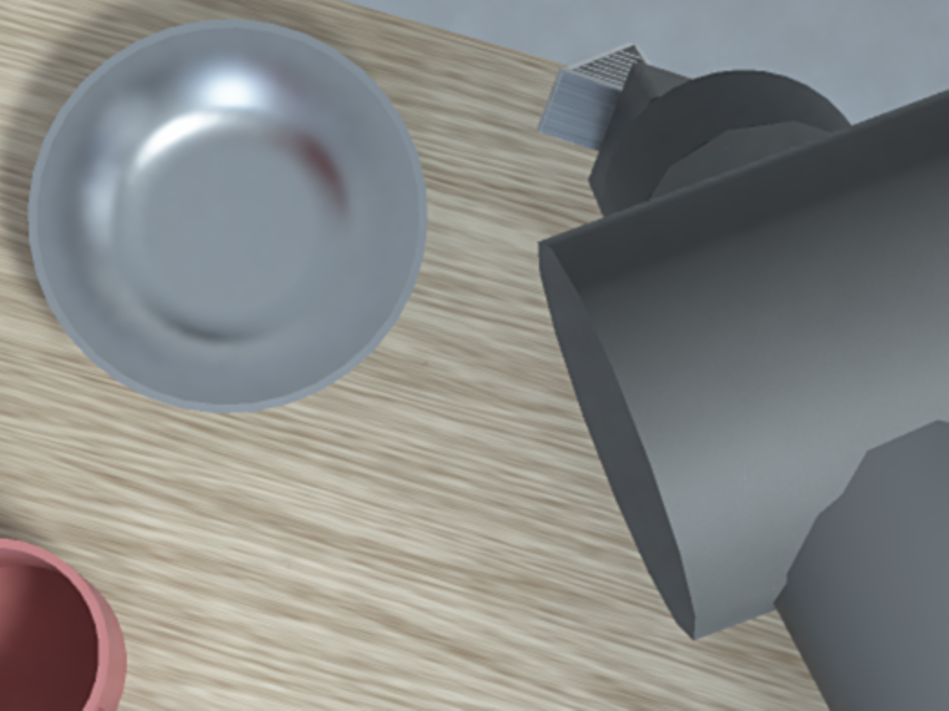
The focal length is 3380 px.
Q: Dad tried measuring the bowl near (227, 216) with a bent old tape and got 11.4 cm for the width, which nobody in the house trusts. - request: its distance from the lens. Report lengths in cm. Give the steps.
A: Physical size ≈ 13.7 cm
Edges: (29, 216), (427, 216)
Size in pixels = 427 - 29 = 398 px
Distance from the camera = focal length * physical size / size in pixels = 3380 * 13.7 / 398 = 116.3 cm
